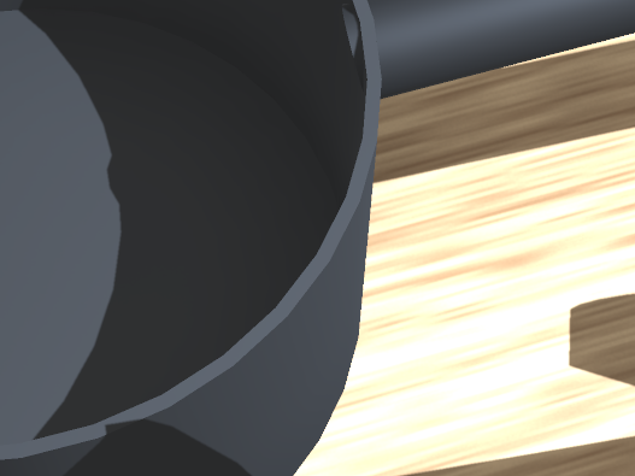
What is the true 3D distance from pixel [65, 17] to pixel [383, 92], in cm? approx. 13.3 cm
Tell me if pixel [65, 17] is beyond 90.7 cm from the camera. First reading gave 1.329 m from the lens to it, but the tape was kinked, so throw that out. no
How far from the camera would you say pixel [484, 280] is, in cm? approx. 54.4 cm
